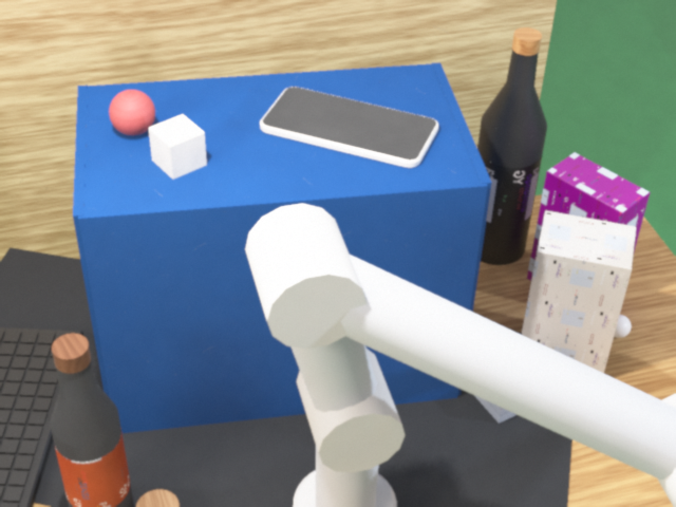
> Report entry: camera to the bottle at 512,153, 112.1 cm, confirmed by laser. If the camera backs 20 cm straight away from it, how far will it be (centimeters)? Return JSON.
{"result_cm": 132.1}
